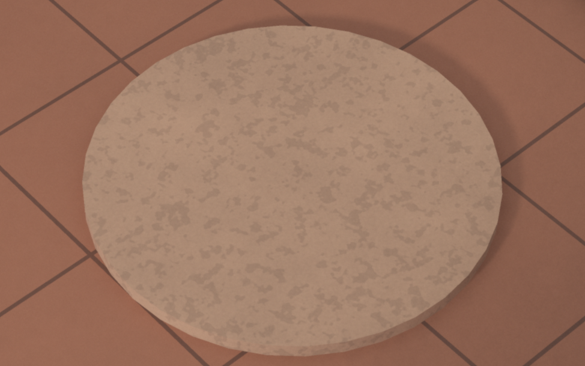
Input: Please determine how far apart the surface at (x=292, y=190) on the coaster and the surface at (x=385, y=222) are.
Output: 2.5 cm
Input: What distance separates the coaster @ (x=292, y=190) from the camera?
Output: 44.2 cm
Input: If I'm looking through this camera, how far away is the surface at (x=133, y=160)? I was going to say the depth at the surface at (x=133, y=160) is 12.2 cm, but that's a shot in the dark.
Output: 44.7 cm
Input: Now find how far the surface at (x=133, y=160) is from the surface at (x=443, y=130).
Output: 7.9 cm
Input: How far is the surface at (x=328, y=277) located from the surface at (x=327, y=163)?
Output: 3.6 cm
